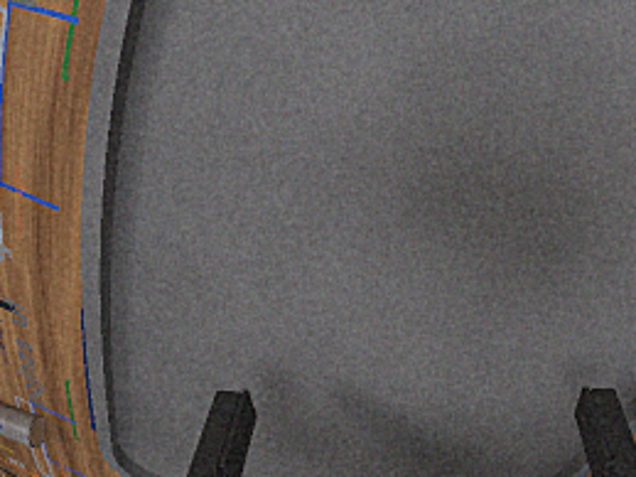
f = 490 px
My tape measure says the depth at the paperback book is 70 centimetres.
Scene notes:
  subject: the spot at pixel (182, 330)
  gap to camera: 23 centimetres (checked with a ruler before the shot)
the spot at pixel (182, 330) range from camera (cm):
23
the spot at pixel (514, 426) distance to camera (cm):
23.4
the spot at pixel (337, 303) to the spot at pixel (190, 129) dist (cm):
9.2
